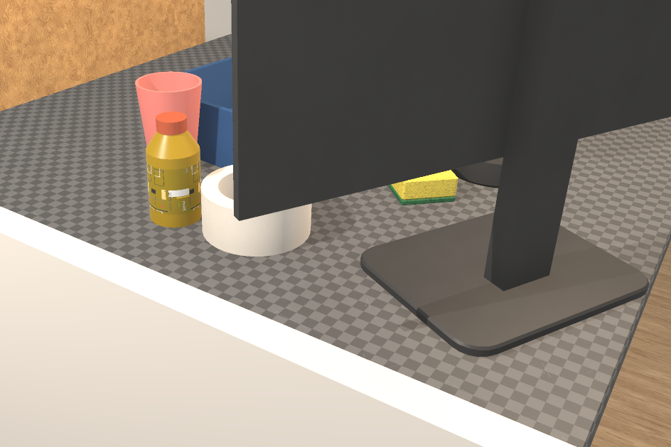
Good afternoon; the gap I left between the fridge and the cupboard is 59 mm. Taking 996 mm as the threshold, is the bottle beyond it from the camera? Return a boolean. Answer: False
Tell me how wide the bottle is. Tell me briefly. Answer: The physical width of the bottle comes out to 51 mm.
